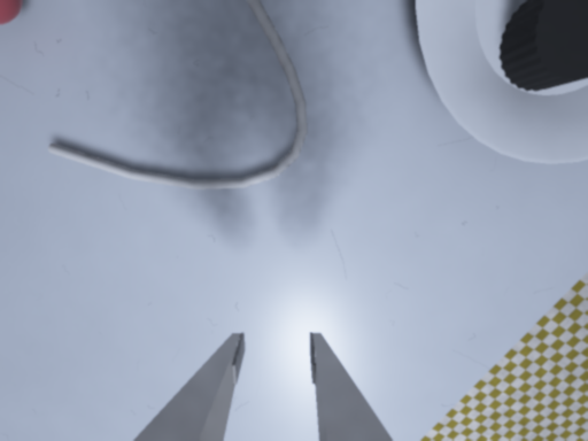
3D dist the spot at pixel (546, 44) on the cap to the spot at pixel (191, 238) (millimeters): 229
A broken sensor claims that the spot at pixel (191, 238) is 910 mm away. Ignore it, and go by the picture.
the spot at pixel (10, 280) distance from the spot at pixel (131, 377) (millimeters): 112
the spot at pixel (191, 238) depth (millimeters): 173
